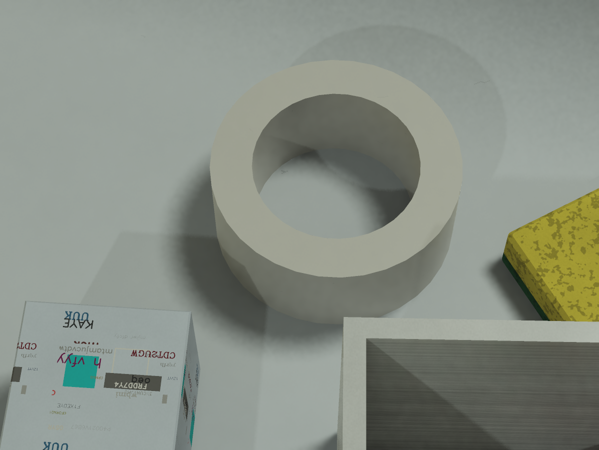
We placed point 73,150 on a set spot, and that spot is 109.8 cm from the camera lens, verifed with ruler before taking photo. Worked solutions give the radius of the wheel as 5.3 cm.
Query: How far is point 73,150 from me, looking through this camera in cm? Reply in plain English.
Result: That's 109.8 cm.
